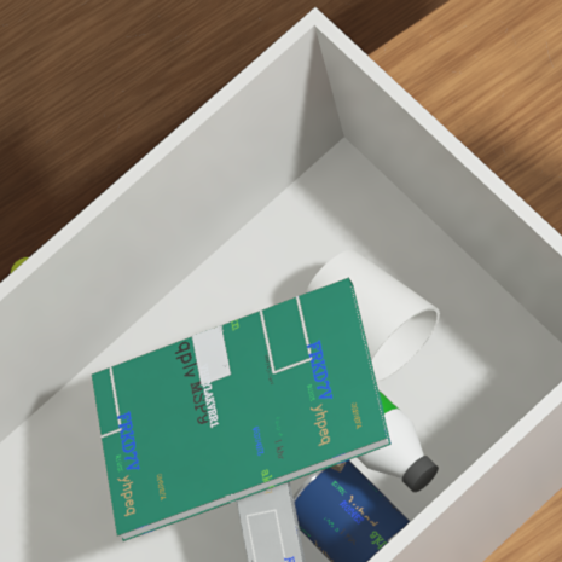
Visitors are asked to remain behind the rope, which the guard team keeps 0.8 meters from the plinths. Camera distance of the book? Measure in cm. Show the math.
Physical span ≈ 24.4 cm
Opposite edges: (104, 457), (372, 360)
Span in pixels = sqrt((372 - 104)^2 + (457 - 360)^2) = 285 px
Focal length ≈ 2250 px
Depth = focal length * physical span / span in pixels = 2250 * 24.4 / 285 = 192.6 cm
